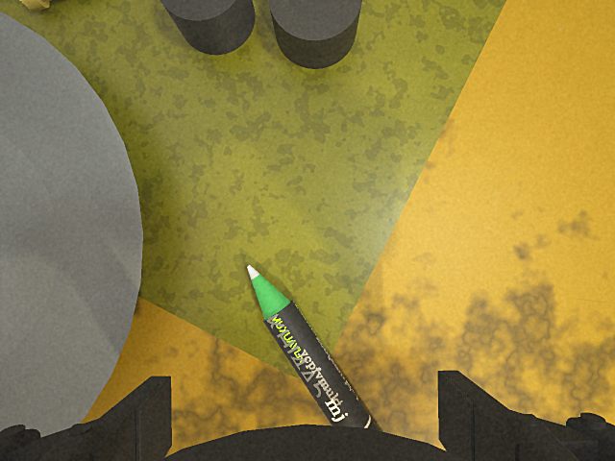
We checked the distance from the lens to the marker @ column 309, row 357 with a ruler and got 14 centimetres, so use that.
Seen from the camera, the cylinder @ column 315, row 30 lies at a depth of 13.8 centimetres.
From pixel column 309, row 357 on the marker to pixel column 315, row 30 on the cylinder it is 13.1 centimetres.
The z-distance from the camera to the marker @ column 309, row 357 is 14 centimetres.
